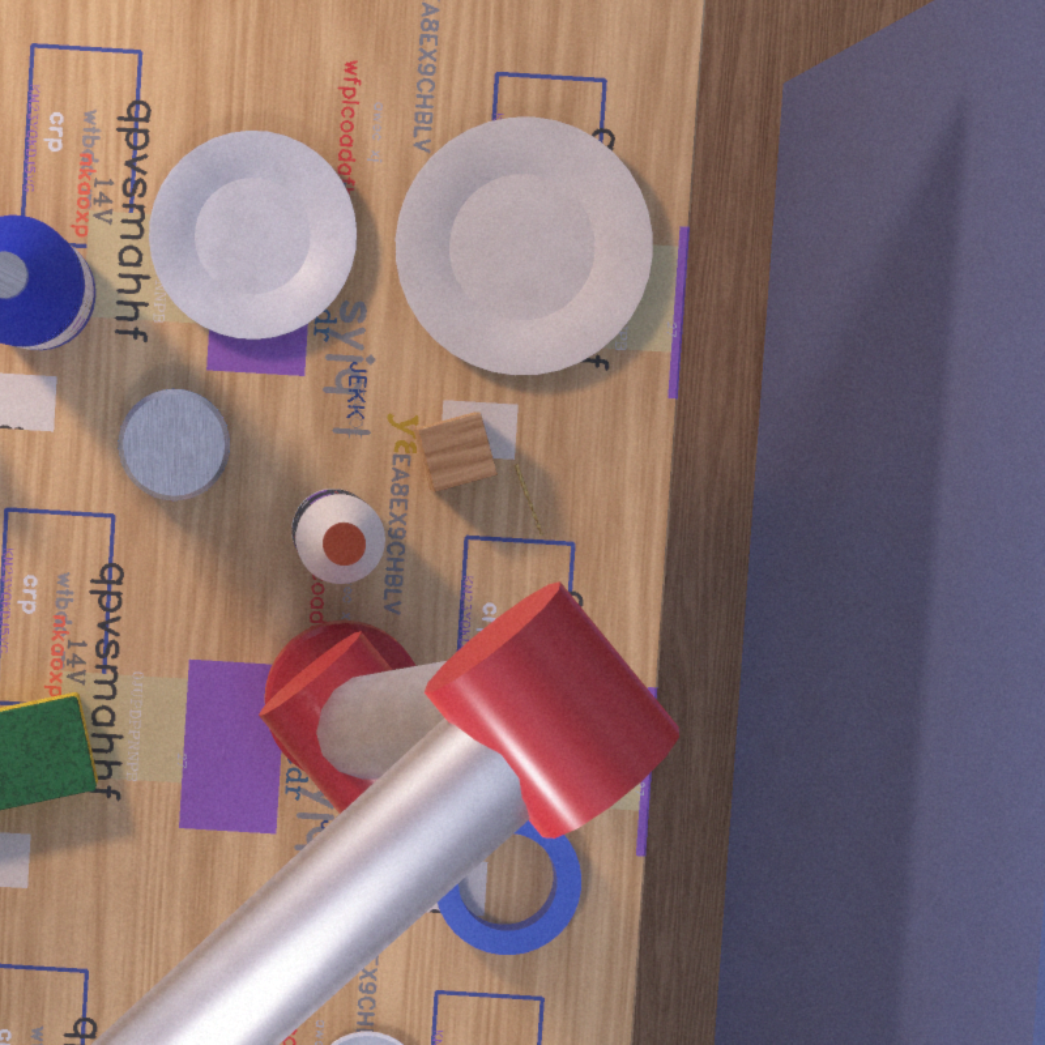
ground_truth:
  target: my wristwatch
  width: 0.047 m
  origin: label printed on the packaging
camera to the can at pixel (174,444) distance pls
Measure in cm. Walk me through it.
Real size ≈ 8.3 cm
Edge pixels: (119, 444), (229, 444)
Apparent size = 229 − 119 = 110 px
Focal length ≈ 2520 px
Depth = focal length × real size / apparent size = 2520 × 8.3 / 110 = 190.1 cm
